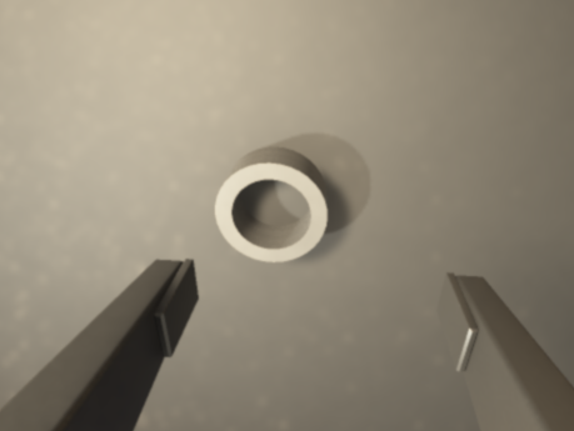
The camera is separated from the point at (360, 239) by 433 mm.
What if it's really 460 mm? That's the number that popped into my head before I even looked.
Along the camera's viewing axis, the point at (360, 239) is 433 mm out.
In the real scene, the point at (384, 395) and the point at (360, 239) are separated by 272 mm, point to point.
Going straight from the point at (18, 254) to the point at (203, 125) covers 275 mm.
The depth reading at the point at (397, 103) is 360 mm.
